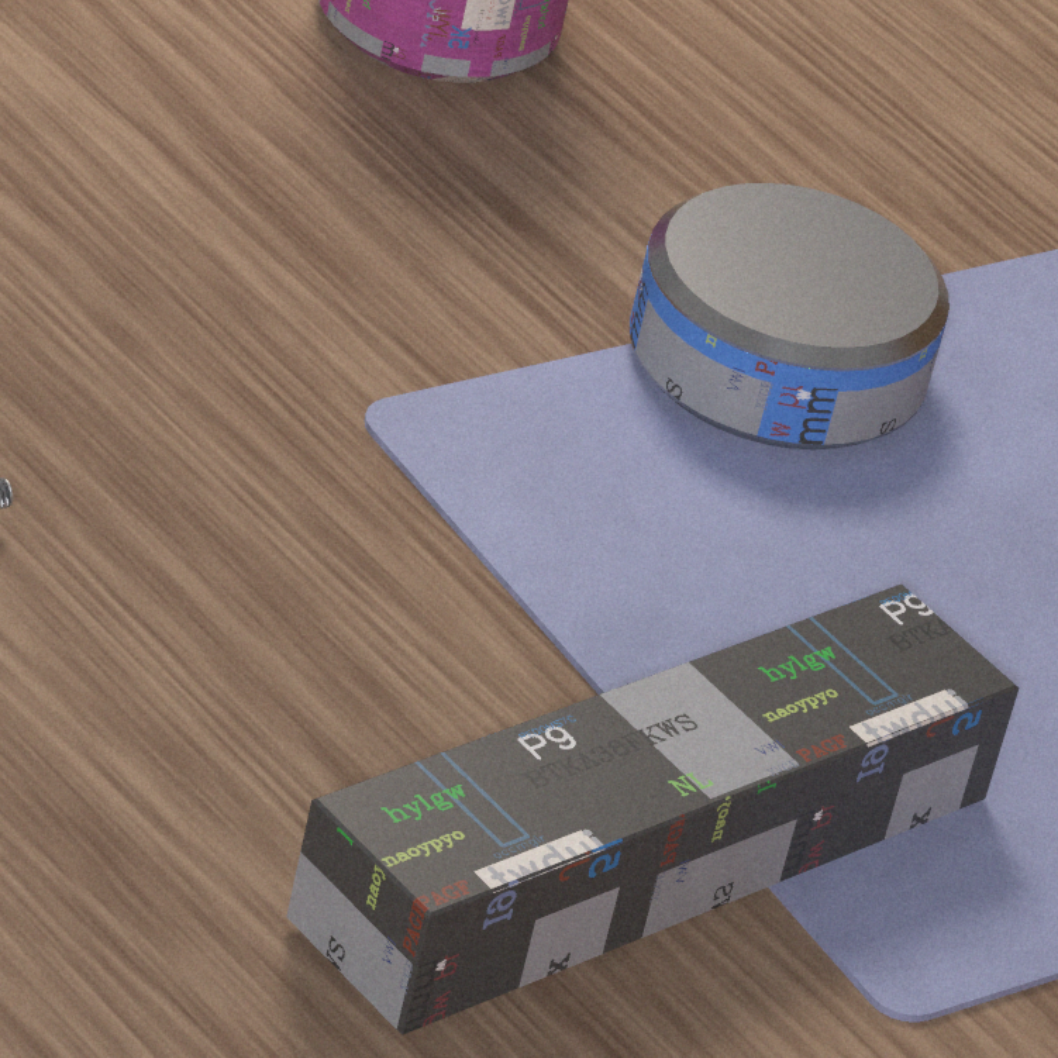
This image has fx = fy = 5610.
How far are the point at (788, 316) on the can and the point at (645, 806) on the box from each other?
0.22 m.
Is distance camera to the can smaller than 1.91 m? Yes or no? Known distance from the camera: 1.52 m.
Yes.
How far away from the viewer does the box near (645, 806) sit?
1.34 m.
